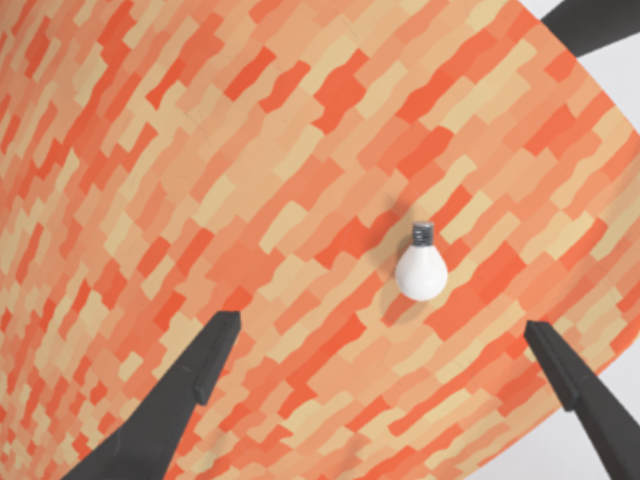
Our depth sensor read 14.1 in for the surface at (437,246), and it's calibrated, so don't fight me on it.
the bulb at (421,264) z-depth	12.8 in
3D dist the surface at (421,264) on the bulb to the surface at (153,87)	11.6 in
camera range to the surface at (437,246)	14.1 in
